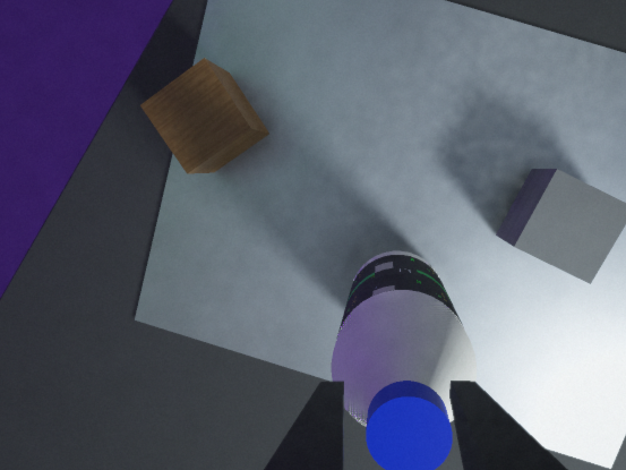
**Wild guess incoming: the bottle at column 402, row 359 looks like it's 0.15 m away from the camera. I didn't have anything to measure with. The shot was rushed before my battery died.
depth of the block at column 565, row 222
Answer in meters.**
0.286 m

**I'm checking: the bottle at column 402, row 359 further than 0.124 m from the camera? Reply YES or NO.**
YES

